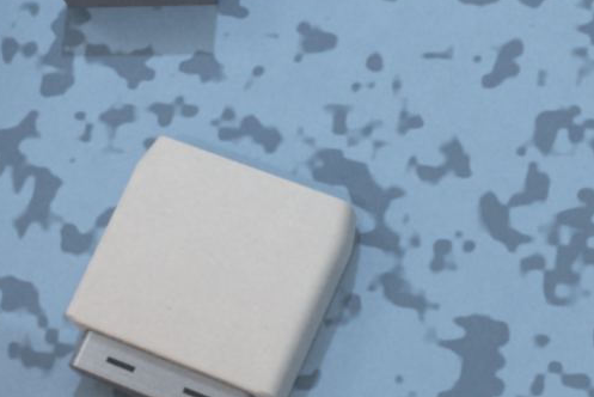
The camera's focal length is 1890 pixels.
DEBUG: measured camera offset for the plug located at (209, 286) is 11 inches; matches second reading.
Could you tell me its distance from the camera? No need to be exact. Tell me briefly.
The camera is 11 inches from the plug located at (209, 286).
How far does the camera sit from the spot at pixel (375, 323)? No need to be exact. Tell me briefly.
Depth: 11 inches.
